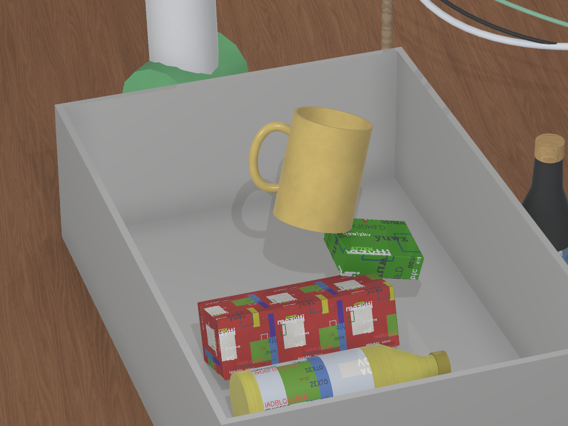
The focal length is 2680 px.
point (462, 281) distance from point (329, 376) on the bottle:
0.31 metres
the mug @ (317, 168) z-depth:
2.75 metres
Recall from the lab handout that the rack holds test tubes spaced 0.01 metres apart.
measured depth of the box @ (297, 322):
2.72 metres
